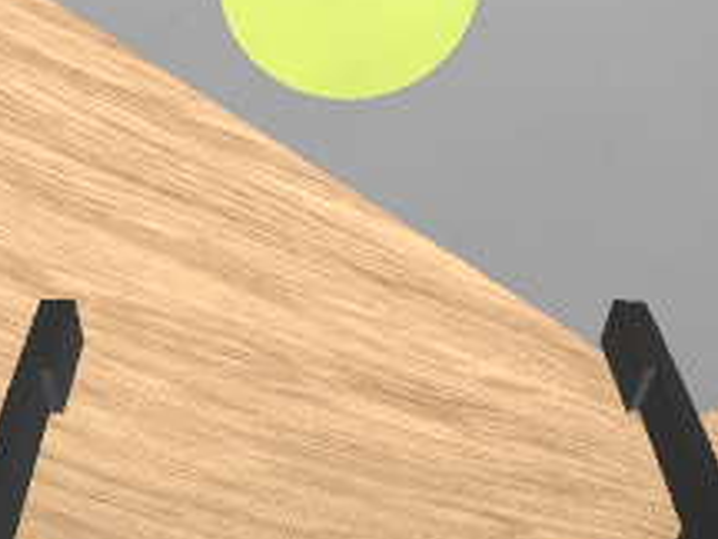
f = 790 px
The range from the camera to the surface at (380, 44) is 0.298 meters.
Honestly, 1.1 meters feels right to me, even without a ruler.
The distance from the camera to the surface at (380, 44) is 0.298 meters.
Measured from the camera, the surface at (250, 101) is 0.313 meters away.
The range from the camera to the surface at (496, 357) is 0.422 meters.
